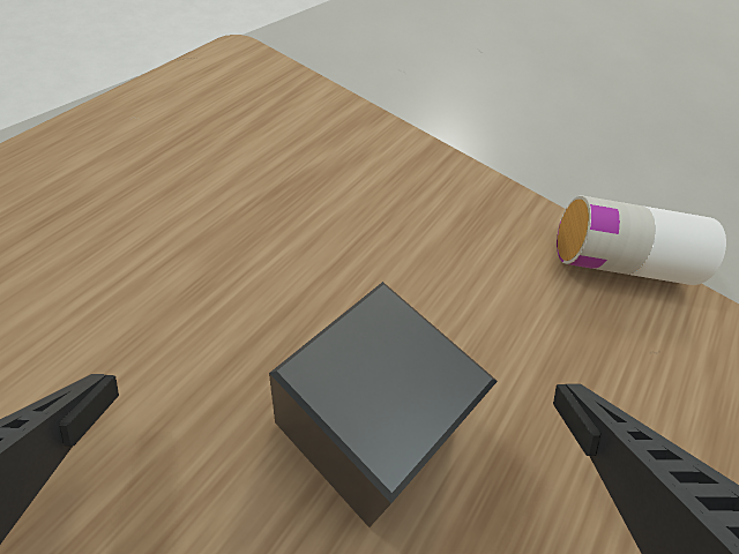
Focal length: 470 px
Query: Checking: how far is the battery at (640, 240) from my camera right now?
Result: Approximately 16.6 cm
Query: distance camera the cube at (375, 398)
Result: Approximately 10.5 cm
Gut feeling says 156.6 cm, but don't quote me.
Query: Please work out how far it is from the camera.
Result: Approximately 10.5 cm
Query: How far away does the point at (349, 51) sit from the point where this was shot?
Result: Approximately 25.4 cm
